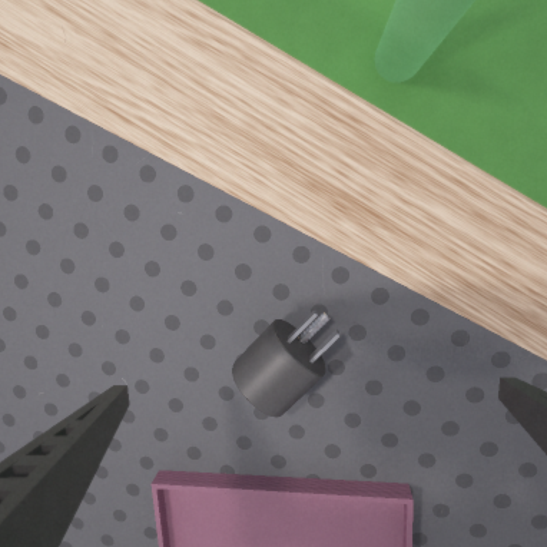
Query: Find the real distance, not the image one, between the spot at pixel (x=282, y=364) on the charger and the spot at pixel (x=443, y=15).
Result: Straight line: 51.7 cm.
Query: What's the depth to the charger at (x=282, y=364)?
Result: I'd estimate 17.1 cm.
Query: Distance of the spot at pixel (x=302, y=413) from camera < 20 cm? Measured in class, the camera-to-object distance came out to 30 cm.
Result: no
